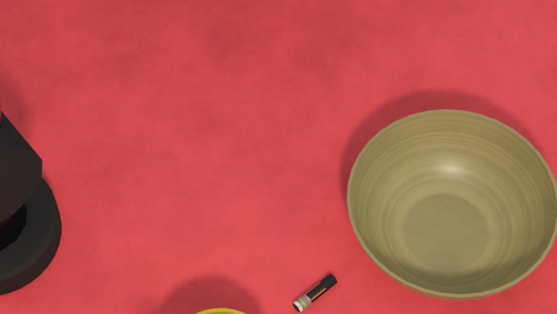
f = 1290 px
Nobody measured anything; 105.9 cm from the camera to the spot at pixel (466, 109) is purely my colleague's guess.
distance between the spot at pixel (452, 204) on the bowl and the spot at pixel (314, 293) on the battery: 15.7 cm
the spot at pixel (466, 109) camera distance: 123.6 cm
